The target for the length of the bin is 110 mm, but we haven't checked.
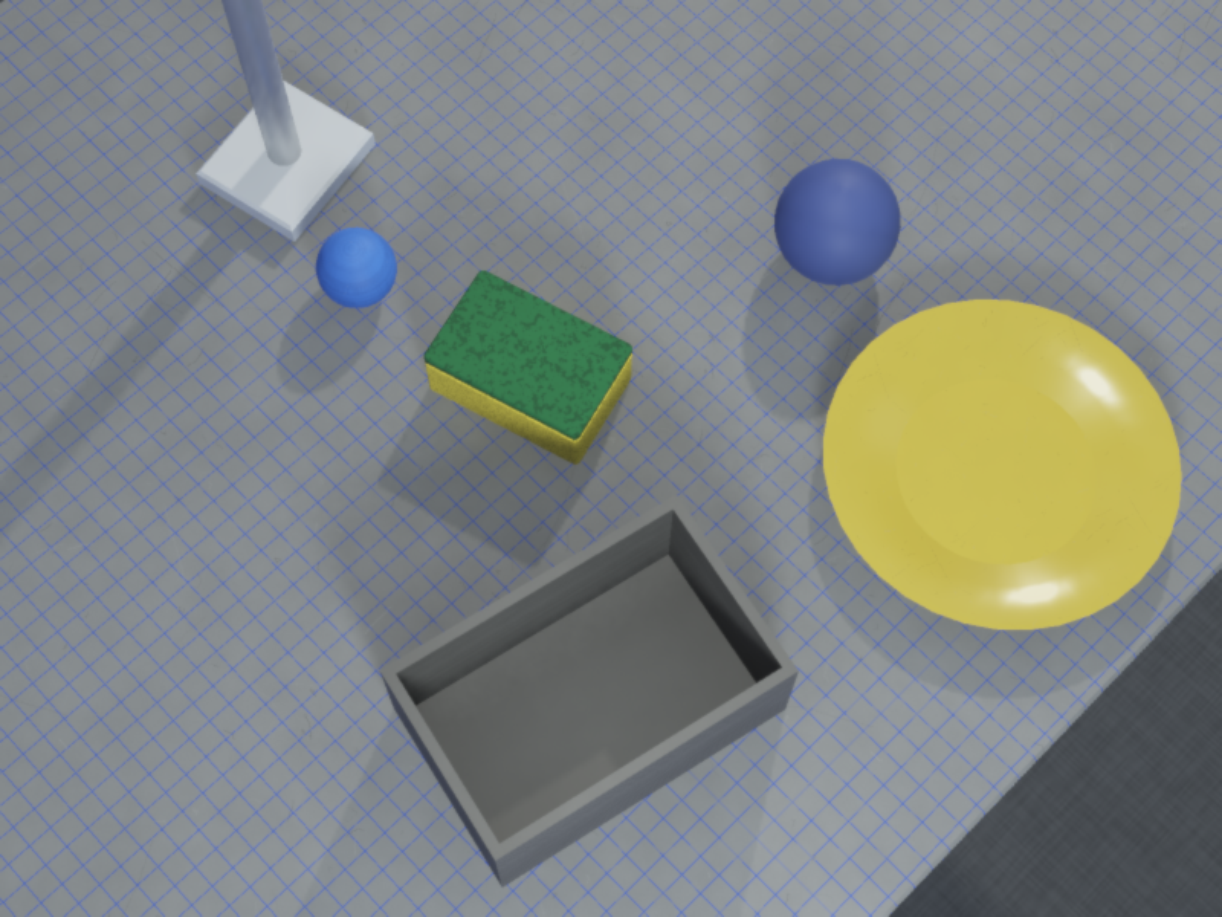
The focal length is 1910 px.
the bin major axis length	166 mm
